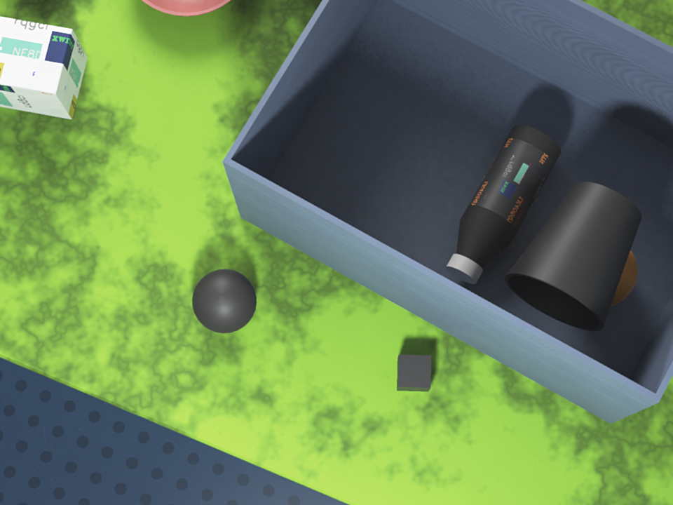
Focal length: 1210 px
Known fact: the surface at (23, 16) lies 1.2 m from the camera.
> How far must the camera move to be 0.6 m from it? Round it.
0.6 m
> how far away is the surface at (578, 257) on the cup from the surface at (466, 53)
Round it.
0.29 m
